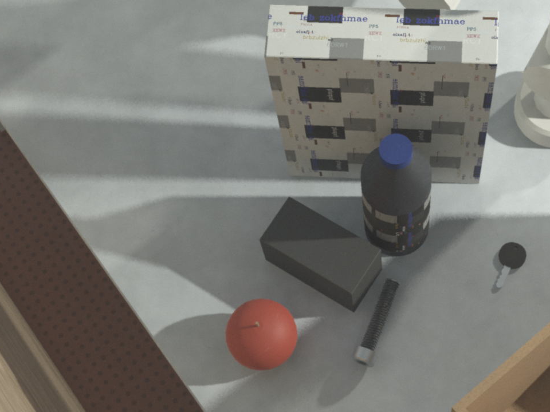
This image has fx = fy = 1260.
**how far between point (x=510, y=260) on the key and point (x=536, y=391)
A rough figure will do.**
0.14 metres.

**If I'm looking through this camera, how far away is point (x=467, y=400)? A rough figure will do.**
1.03 metres.

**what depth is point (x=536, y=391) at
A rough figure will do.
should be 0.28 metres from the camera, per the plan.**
1.24 metres.

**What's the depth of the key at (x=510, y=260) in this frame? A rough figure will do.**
1.29 metres.

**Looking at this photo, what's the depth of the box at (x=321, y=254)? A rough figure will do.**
1.25 metres.

